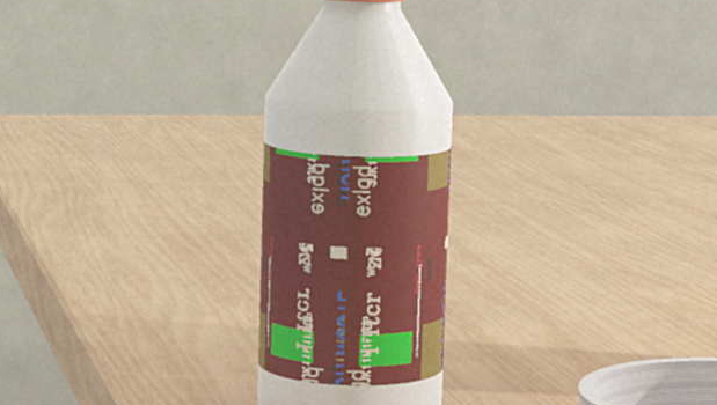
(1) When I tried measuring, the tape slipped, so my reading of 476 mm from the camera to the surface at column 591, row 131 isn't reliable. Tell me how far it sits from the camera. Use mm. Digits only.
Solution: 1609
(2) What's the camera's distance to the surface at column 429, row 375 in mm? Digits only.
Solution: 831
